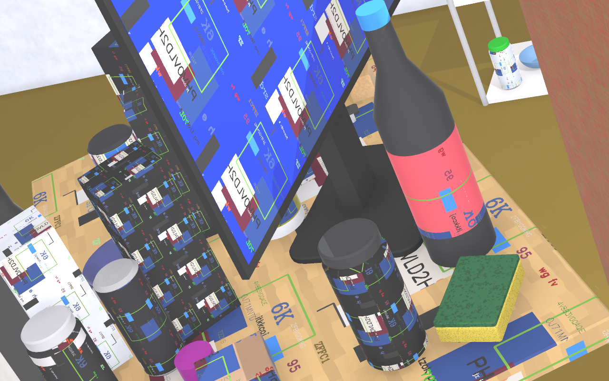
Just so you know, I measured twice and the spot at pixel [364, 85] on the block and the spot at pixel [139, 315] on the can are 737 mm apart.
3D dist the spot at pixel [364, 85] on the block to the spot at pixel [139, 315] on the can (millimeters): 737
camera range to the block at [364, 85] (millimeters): 2241
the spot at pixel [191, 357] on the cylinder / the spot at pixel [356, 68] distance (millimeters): 543
